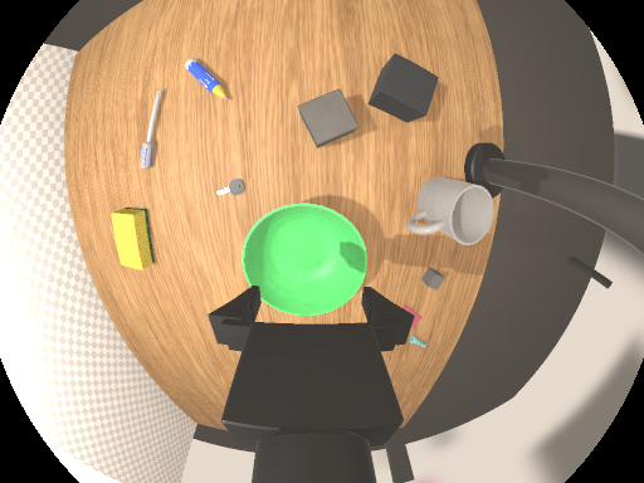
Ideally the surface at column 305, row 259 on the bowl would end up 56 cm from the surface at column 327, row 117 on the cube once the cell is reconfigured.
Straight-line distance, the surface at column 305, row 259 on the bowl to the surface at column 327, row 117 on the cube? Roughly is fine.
19 cm.

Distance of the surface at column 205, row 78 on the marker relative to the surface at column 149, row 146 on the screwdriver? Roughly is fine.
13 cm.

